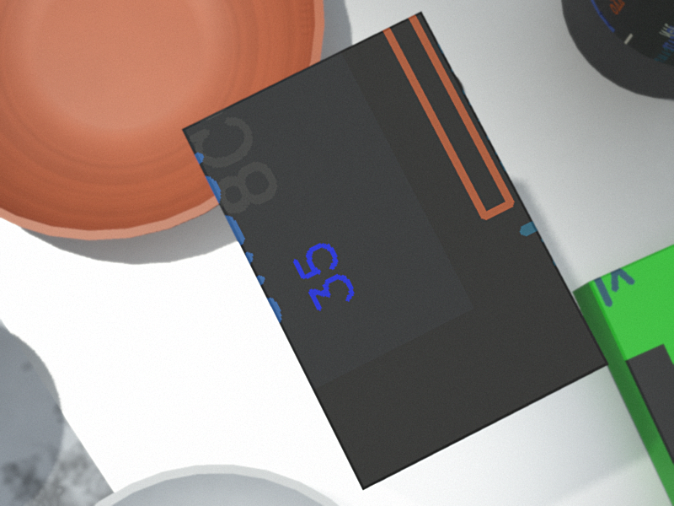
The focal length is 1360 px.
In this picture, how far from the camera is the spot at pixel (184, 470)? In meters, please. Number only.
0.424
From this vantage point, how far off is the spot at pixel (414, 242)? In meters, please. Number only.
0.31
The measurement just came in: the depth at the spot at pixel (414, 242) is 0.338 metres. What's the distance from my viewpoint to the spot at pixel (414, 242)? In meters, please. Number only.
0.338
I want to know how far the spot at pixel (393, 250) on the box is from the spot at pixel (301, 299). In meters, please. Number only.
0.026
